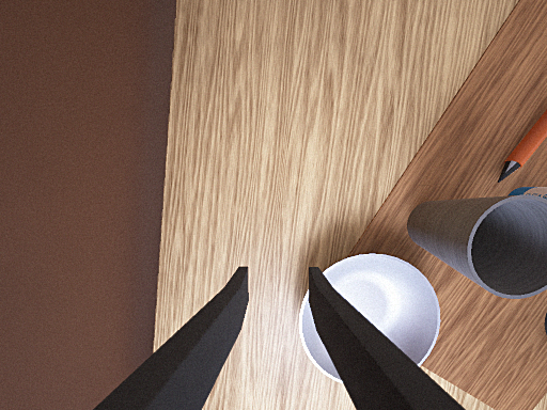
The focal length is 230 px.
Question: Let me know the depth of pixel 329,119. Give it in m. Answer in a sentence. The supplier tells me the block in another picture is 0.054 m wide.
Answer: Measured from the camera, pixel 329,119 is 0.269 m away.

